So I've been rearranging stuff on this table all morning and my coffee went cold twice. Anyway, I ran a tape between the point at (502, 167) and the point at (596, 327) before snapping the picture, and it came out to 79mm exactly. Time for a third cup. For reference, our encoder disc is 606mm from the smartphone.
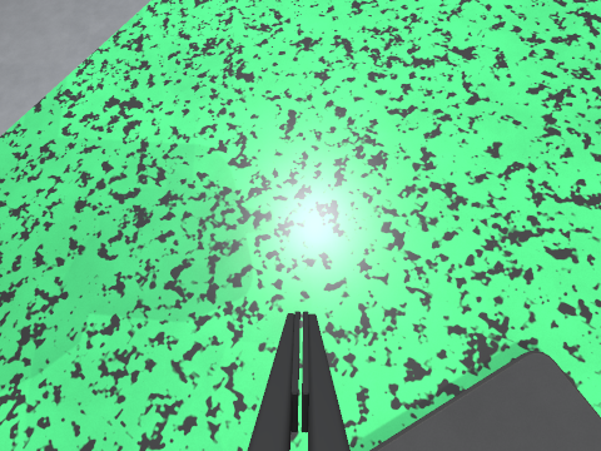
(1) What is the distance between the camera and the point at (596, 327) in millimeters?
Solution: 161mm
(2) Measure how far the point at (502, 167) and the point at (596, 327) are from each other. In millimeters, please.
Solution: 79mm
